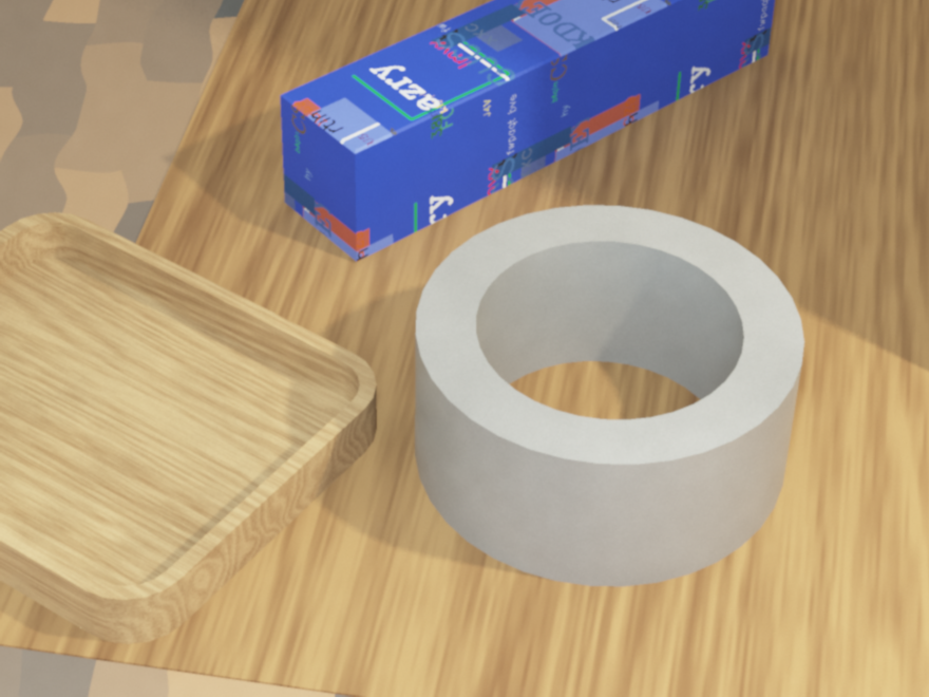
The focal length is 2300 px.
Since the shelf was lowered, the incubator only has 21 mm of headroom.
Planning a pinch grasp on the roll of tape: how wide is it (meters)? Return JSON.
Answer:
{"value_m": 0.106}
